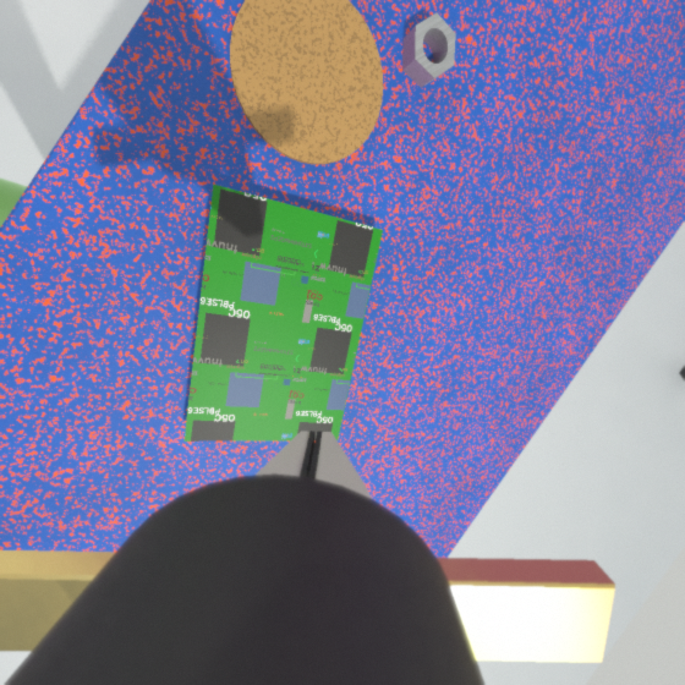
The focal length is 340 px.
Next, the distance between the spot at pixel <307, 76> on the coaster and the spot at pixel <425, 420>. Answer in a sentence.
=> Taking depth into account, the spot at pixel <307, 76> on the coaster and the spot at pixel <425, 420> are 29.8 centimeters apart.
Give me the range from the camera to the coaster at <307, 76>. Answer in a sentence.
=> The depth at the coaster at <307, 76> is 22.1 centimeters.
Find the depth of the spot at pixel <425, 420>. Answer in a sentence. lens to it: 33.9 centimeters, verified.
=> The spot at pixel <425, 420> sits 33.9 centimeters from the camera.
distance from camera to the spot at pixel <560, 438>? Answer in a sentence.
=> Seen from the camera, the spot at pixel <560, 438> lies at a depth of 198.4 centimeters.
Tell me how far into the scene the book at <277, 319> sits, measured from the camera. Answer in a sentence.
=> Relative to the camera, the book at <277, 319> sits at a depth of 24.3 centimeters.
